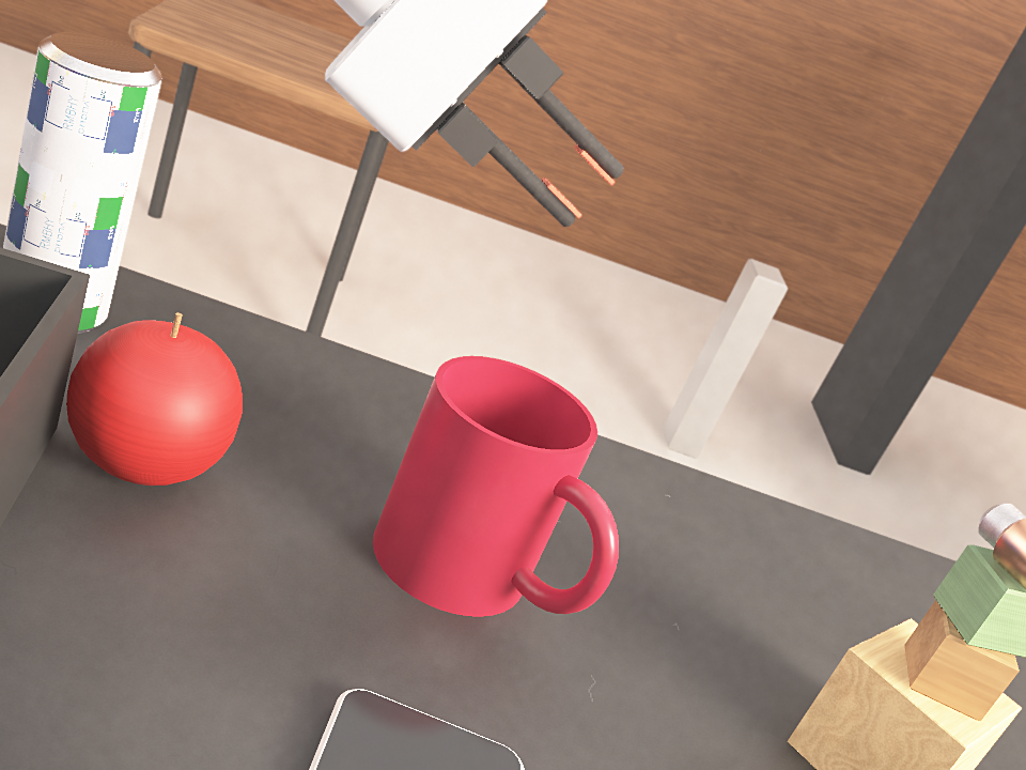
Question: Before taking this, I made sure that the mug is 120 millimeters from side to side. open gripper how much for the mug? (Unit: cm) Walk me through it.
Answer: Actual size: about 12.0 cm (your figure)
So the width is 12.0 cm.
